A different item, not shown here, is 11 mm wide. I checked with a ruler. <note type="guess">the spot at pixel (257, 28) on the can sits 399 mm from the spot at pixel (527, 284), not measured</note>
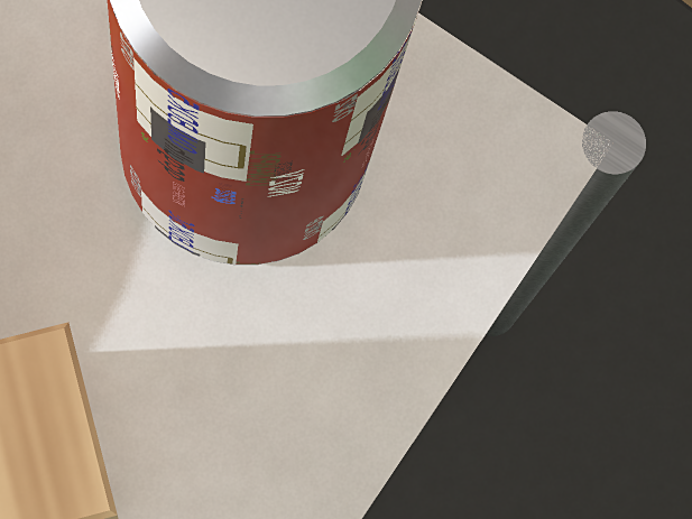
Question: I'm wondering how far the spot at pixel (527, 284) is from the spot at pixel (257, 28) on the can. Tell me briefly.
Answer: Straight line: 276 mm.

